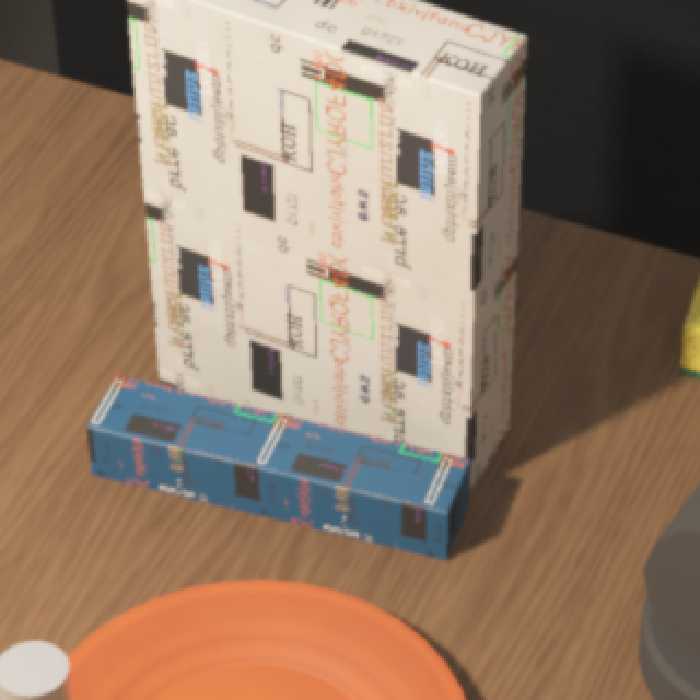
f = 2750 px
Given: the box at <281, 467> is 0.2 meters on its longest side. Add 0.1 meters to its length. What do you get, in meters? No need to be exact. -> 0.3 meters
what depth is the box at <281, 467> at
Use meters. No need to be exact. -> approximately 1.4 meters
